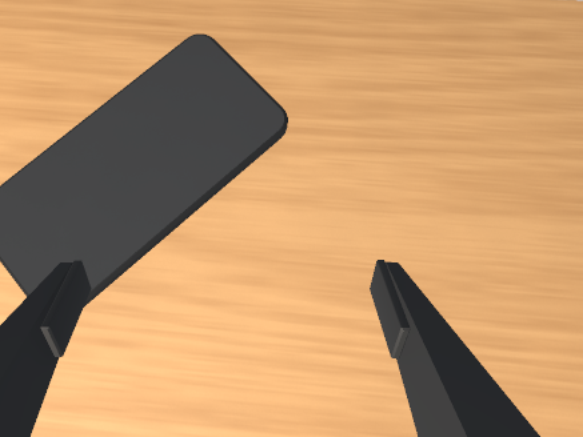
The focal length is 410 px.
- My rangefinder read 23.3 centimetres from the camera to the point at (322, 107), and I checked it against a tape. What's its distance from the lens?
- 23.3 centimetres
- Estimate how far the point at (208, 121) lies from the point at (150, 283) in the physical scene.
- about 9.1 centimetres
